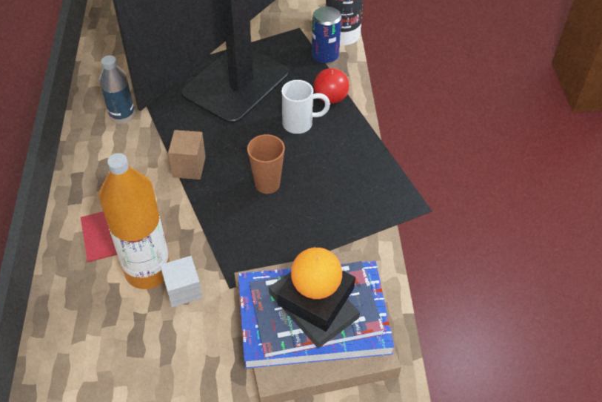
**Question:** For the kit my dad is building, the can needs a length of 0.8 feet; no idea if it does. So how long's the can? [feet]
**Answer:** 0.4 feet

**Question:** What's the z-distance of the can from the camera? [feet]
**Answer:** 5.5 feet

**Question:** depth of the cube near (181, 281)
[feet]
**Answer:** 4.3 feet

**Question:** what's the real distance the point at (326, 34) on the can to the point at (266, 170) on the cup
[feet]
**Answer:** 1.4 feet

